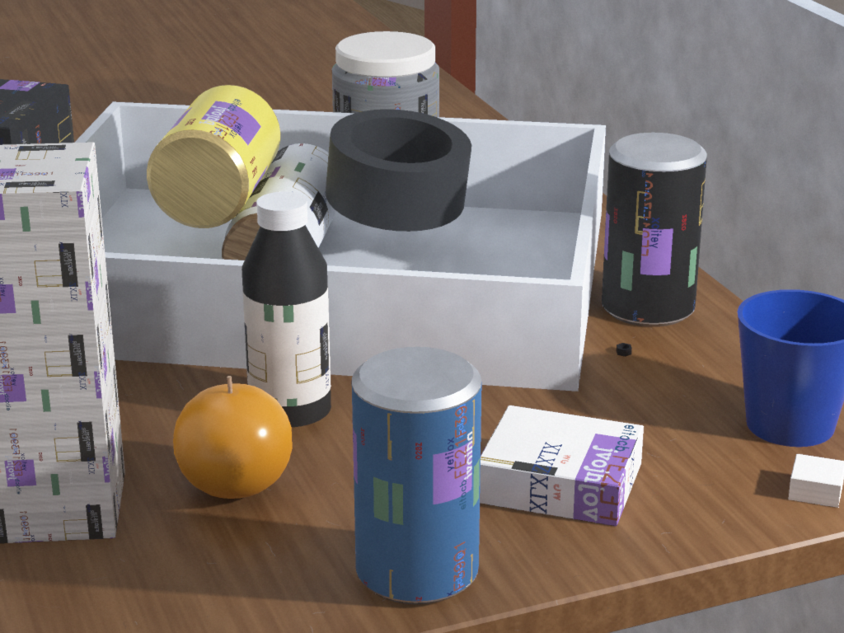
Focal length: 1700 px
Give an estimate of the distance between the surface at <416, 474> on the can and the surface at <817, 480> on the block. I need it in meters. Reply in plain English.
The distance from the surface at <416, 474> on the can to the surface at <817, 480> on the block is 0.258 meters.

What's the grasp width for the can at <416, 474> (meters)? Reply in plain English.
The width of the can at <416, 474> is 0.065 meters.

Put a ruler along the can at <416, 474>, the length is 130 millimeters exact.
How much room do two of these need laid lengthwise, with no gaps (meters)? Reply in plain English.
That would be 0.26 meters.

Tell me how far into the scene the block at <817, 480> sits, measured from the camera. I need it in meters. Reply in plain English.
Measured from the camera, the block at <817, 480> is 0.945 meters away.

